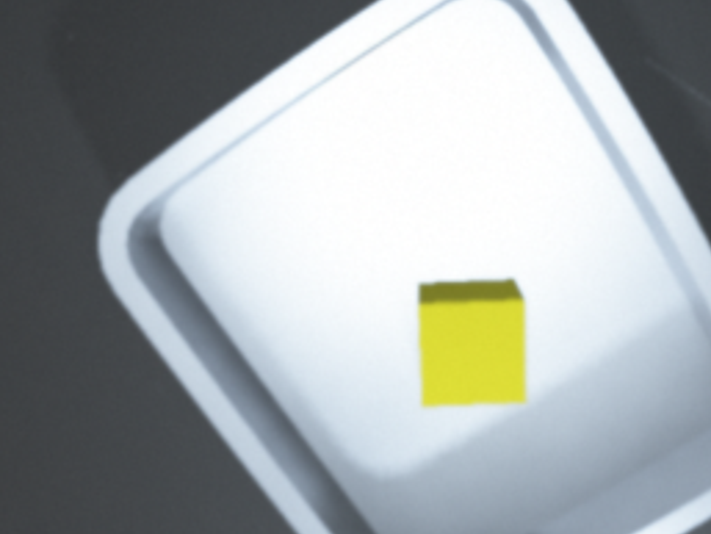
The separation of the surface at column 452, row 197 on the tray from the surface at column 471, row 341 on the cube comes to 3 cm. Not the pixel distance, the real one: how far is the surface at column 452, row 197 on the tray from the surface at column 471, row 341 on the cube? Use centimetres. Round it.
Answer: 3
